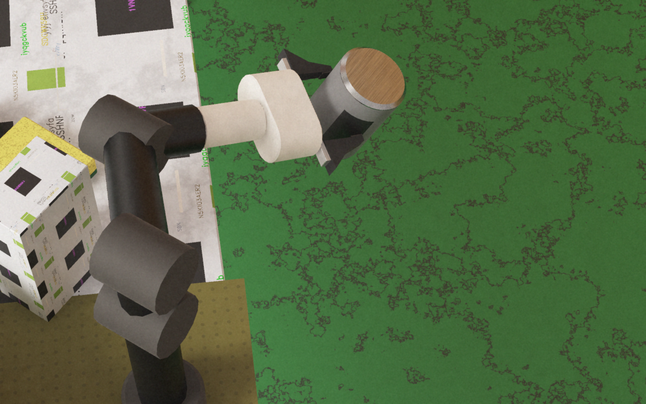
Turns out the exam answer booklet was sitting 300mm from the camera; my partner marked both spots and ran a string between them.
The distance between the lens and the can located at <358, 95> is 1272mm.
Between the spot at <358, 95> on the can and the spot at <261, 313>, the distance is 950mm.
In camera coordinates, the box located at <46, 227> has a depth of 1221mm.
